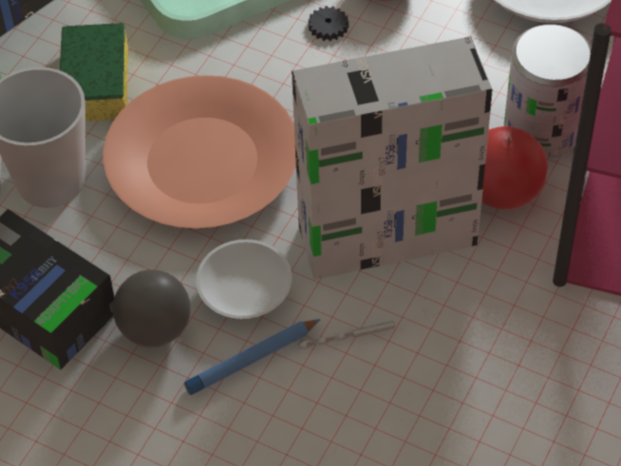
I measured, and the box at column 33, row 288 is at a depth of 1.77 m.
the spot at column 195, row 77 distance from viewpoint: 2 m
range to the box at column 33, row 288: 1.77 m
